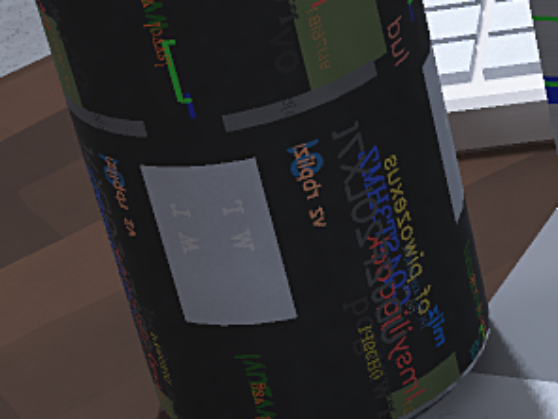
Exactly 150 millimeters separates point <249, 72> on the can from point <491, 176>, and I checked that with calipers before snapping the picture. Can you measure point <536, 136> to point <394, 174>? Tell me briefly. I get 128 millimeters.
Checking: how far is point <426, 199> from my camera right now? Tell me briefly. The depth is 404 millimeters.
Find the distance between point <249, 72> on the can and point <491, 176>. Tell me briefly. I get 150 millimeters.
